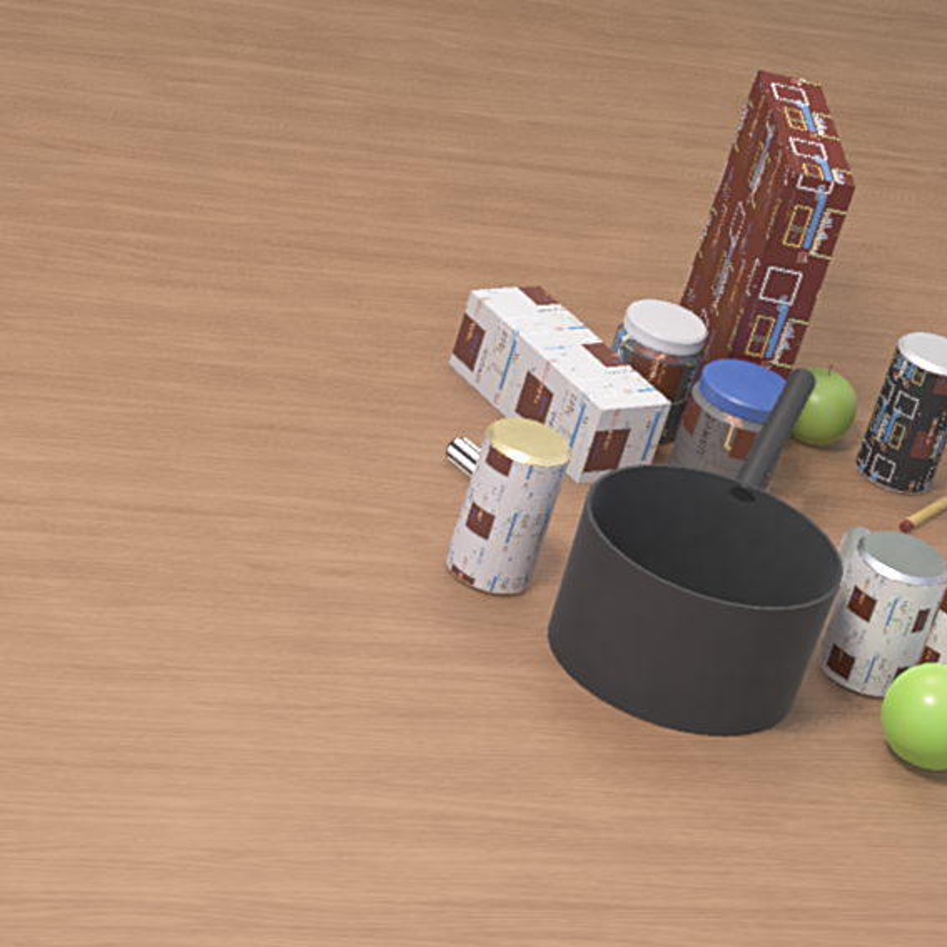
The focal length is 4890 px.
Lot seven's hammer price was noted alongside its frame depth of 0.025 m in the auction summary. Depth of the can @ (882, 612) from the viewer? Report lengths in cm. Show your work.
Physical size ≈ 12.6 cm
Edges: (854, 691), (911, 536)
Size in the image = √((911 - 854)² + (691 - 536)²) = 165 px
Distance from the camera = focal length · physical size / size in the image = 4890 · 12.6 / 165 = 373.4 cm
